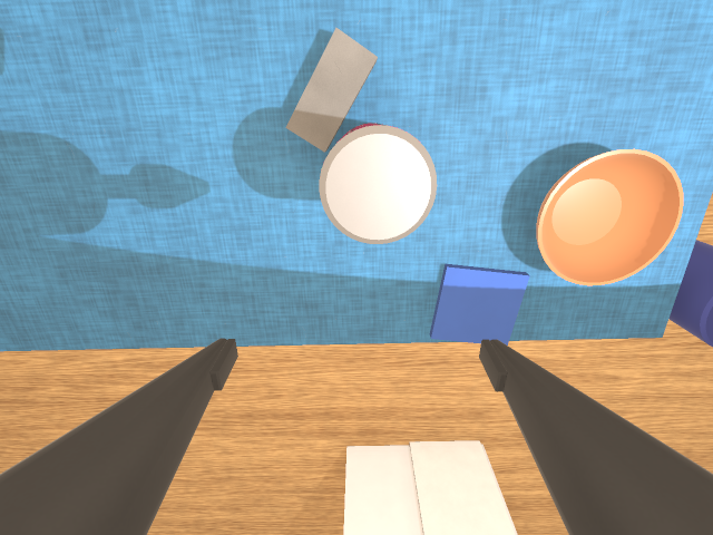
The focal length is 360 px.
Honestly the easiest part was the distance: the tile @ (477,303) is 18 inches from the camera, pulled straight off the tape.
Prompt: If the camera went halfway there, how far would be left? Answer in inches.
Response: 9 inches.

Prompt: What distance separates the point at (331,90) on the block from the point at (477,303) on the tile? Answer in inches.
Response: 11.9 inches.

